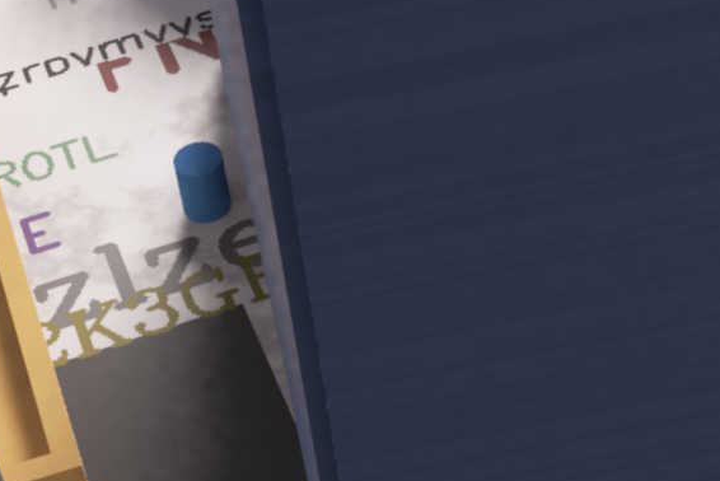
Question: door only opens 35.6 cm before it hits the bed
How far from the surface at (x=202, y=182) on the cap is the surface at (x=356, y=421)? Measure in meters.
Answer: 0.225

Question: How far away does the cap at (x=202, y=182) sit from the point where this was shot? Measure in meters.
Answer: 0.563

